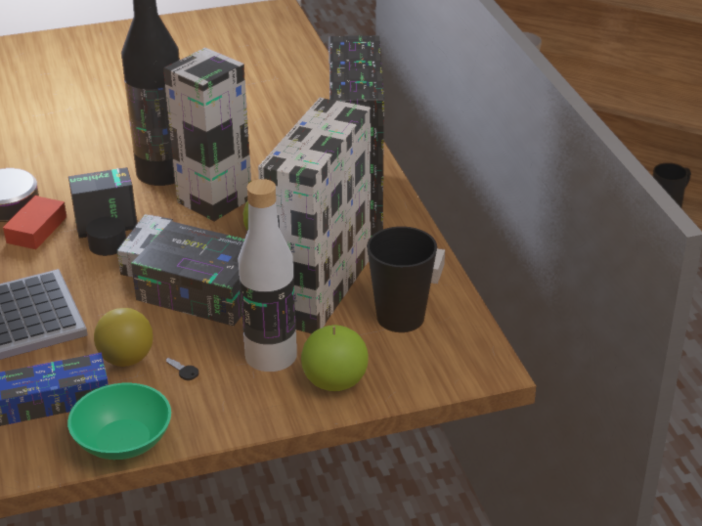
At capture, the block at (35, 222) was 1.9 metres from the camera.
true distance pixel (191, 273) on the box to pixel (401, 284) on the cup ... 0.28 metres
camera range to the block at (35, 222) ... 1.9 metres
